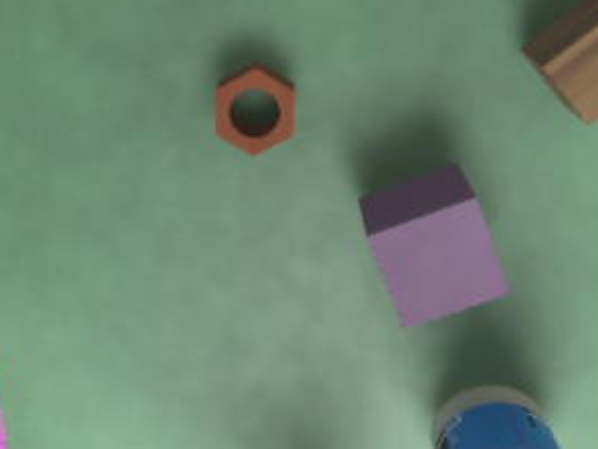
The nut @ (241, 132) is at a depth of 378 millimetres.
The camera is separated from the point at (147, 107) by 387 millimetres.
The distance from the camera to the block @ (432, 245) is 365 millimetres.
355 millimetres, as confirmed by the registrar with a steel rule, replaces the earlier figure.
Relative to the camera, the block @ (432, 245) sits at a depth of 355 millimetres.
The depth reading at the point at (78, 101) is 375 millimetres.
